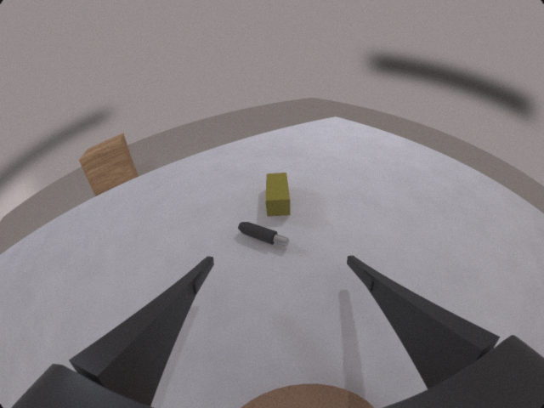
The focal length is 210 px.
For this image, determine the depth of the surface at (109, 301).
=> The surface at (109, 301) sits about 14.1 cm away.
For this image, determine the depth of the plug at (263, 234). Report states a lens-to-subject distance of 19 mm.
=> 19 mm can't be right. It looks like about 19 cm.
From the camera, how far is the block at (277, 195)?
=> Maybe 22.2 cm.
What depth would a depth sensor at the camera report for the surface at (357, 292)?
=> Roughly 14.5 cm from the viewpoint.
